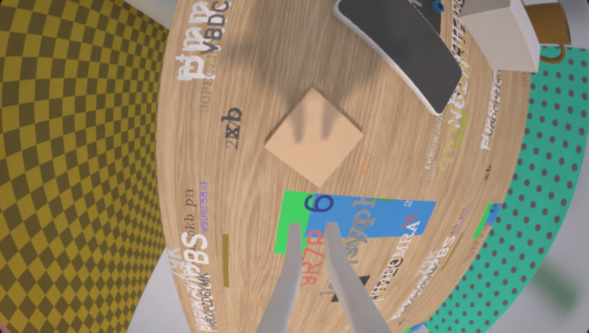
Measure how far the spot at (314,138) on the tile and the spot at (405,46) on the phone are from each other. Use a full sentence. Measured point to point, the spot at (314,138) on the tile and the spot at (405,46) on the phone are 118 millimeters apart.
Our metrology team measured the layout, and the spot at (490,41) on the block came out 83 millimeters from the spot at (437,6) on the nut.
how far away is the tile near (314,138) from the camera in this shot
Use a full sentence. The range from the camera to the tile near (314,138) is 162 millimeters.
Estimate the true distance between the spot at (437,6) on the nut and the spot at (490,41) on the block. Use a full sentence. The distance from the spot at (437,6) on the nut to the spot at (490,41) on the block is 83 millimeters.
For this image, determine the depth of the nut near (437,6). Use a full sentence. The camera sees the nut near (437,6) at a depth of 134 millimeters.
